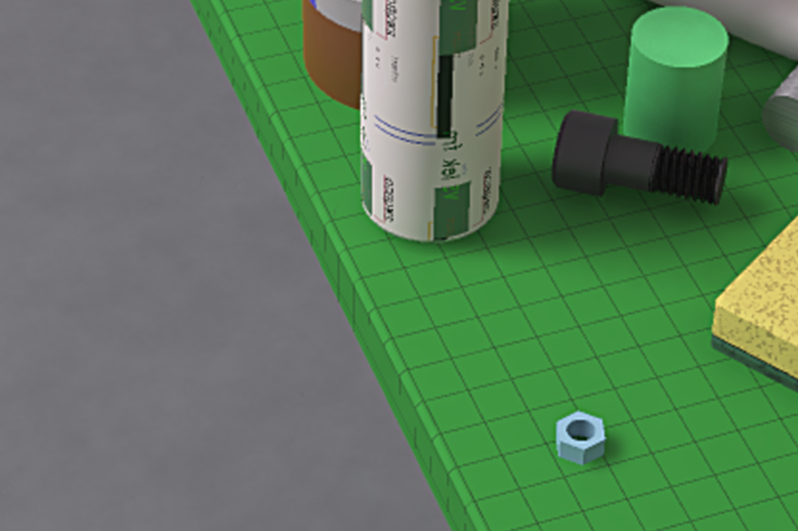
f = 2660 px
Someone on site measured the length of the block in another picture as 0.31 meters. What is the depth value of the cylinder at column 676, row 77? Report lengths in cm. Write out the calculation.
Physical size ~ 5.3 cm
Edges: (666, 143), (683, 8)
Apparent size = sqrt((683 - 666)**2 + (143 - 8)**2) = 136 px
Depth = focal length * physical size / apparent size = 2660 * 5.3 / 136 = 103.7 cm
